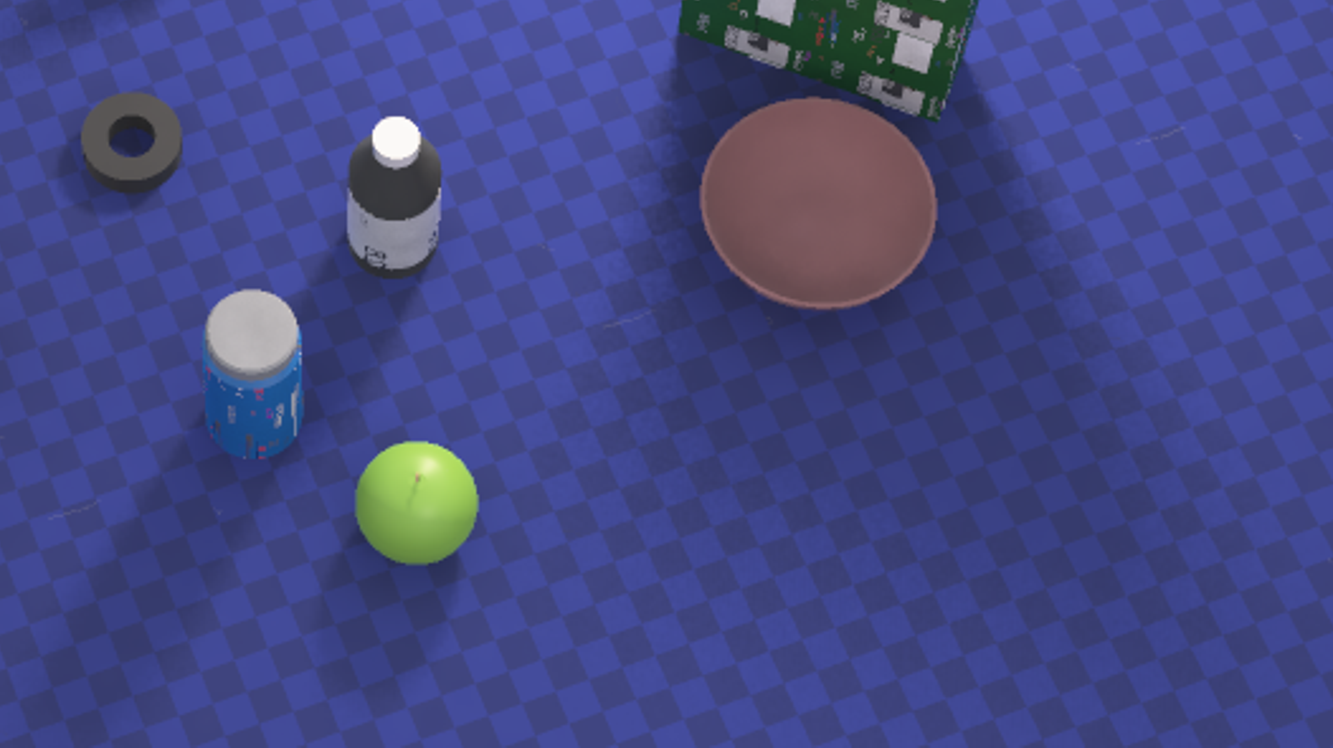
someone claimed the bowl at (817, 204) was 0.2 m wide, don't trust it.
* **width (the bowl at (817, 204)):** 0.15 m
